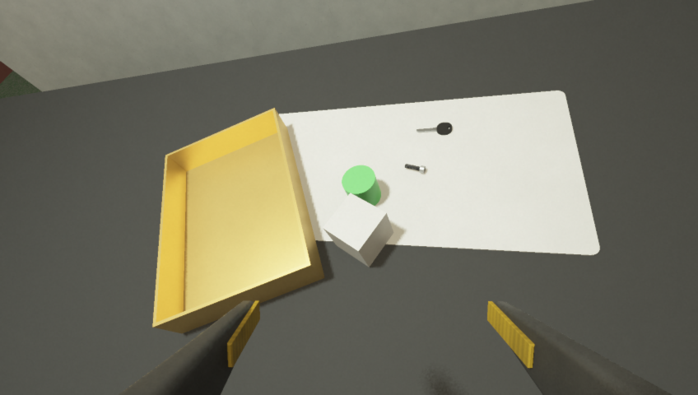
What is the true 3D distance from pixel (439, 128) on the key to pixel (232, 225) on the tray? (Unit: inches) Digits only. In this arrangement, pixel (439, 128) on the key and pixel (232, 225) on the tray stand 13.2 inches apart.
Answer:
13.2
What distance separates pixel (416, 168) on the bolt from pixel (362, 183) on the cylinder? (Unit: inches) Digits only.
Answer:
3.3
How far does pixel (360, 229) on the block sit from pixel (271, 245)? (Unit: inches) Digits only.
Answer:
5.8
